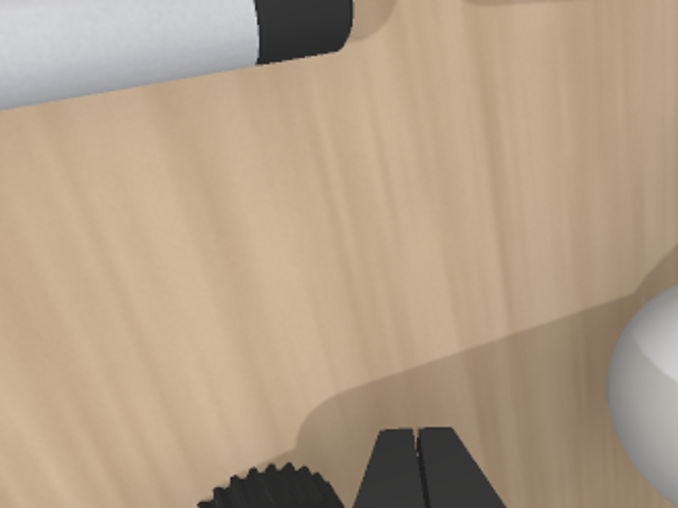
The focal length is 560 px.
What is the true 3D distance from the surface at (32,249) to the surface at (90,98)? Approx. 2.3 cm.
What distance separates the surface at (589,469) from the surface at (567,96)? Approx. 10 cm.
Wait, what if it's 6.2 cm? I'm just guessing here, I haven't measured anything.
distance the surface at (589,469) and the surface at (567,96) Approx. 10 cm.
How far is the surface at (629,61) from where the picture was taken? Approx. 11.8 cm.
